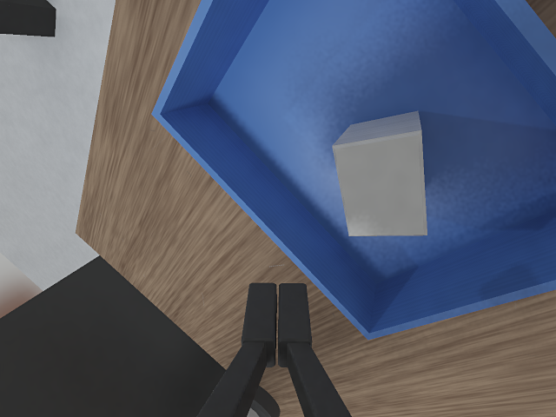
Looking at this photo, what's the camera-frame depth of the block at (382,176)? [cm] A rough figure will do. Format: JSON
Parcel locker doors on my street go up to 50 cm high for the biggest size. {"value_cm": 11}
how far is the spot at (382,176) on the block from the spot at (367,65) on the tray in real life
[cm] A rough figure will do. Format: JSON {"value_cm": 6}
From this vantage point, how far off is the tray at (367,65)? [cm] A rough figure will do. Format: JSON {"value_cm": 13}
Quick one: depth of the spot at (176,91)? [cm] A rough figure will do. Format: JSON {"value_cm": 14}
